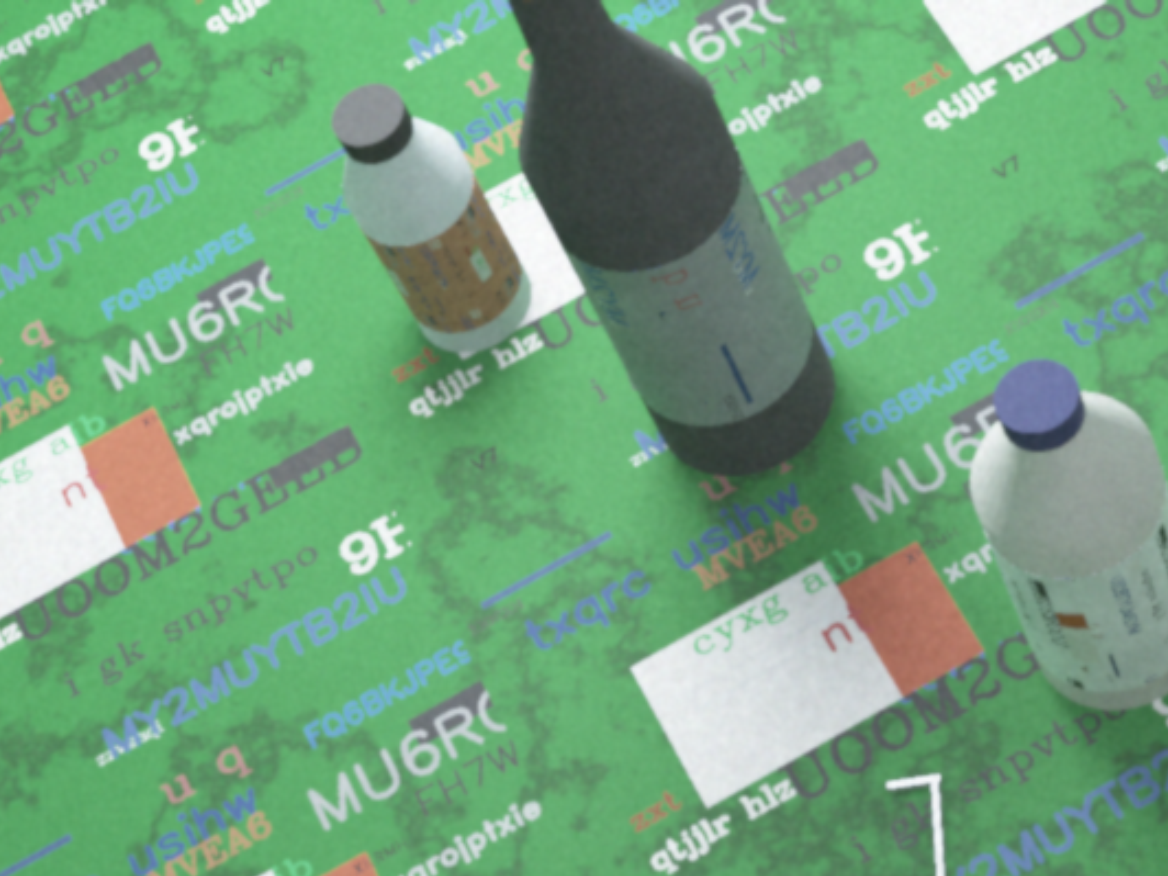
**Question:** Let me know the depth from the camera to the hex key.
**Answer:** 1.41 m

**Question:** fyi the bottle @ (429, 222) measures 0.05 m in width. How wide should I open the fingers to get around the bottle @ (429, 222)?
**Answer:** 0.05 m

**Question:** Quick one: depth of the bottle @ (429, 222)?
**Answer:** 1.52 m

